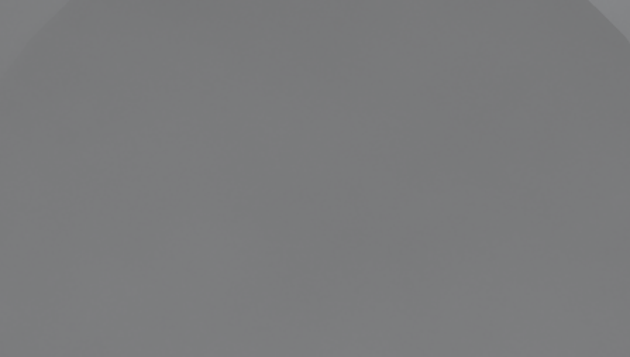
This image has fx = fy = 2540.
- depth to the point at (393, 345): 17.6 inches.
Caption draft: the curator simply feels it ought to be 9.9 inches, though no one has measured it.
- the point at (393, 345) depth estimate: 17.6 inches.
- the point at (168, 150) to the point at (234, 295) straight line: 1.2 inches.
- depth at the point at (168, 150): 18.3 inches.
